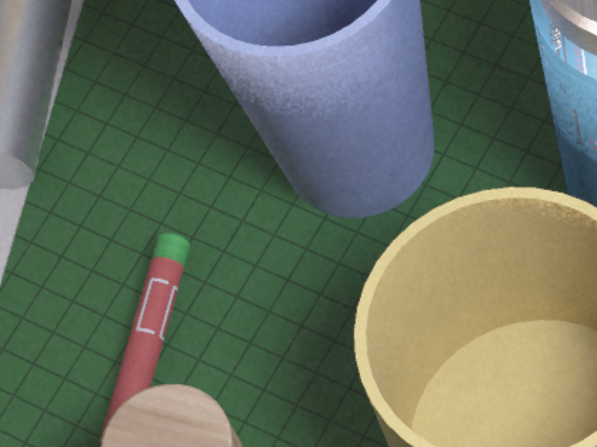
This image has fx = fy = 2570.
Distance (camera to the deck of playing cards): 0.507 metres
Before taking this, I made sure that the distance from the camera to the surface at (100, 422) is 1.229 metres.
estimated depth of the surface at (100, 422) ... 1.229 metres.
